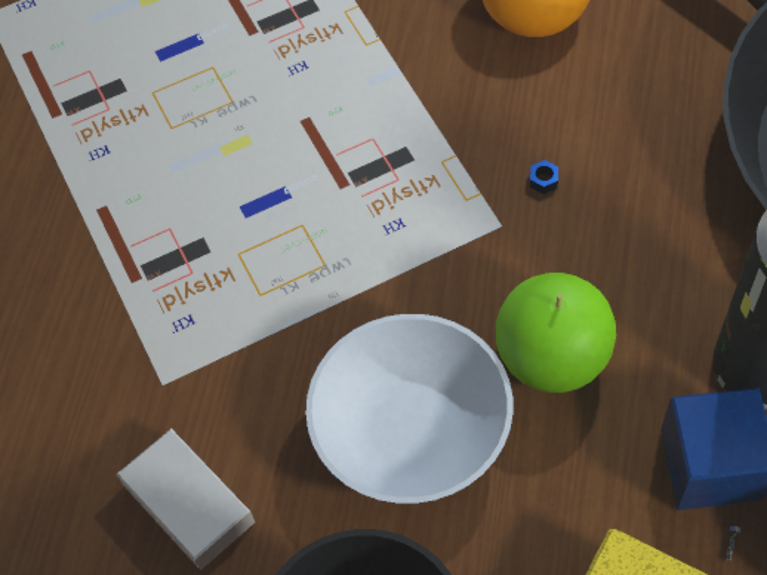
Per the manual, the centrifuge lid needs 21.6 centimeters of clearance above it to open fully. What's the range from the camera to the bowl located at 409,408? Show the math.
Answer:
True size ≈ 10.4 cm
Opposite edges: (307, 409), (511, 409)
Size in pixels = 511 - 307 = 204 px
Focal length ≈ 1300 px
Depth = focal length × true size / size in pixels = 1300 × 10.4 / 204 = 66.3 cm
